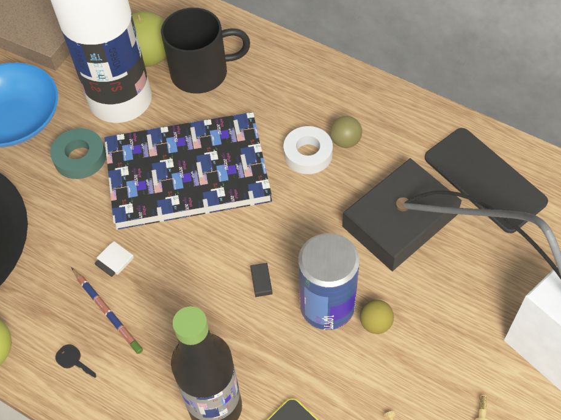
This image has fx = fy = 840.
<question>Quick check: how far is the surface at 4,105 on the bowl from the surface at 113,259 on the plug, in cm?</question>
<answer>30.5 centimetres</answer>
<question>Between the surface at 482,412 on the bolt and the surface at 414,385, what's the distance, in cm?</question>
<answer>8.1 centimetres</answer>
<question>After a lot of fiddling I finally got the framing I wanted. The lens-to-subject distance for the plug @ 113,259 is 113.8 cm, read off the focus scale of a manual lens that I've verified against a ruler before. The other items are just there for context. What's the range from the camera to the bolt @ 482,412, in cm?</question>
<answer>100.5 centimetres</answer>
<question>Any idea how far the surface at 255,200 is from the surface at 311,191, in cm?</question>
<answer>8.1 centimetres</answer>
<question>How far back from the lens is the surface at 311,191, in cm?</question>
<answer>119.4 centimetres</answer>
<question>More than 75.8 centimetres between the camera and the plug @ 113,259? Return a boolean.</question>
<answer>True</answer>
